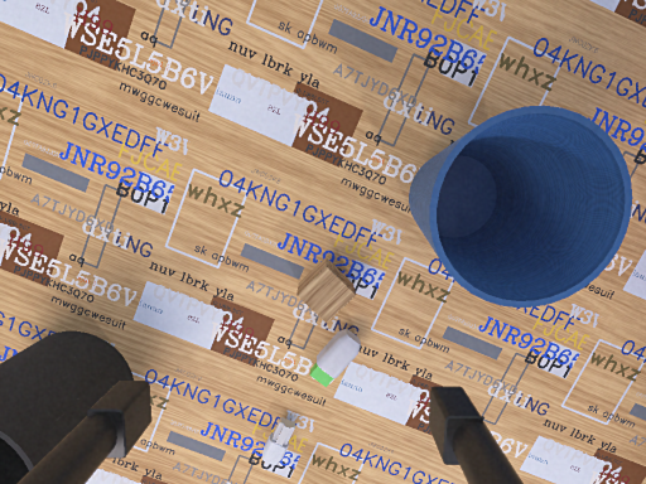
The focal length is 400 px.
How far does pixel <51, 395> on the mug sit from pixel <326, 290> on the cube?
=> 0.163 m
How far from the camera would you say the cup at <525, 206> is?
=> 0.231 m
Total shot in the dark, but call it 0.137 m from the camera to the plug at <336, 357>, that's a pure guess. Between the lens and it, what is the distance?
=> 0.264 m
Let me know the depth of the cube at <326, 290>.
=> 0.247 m
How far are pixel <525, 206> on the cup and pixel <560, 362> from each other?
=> 0.131 m
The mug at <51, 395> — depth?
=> 0.218 m
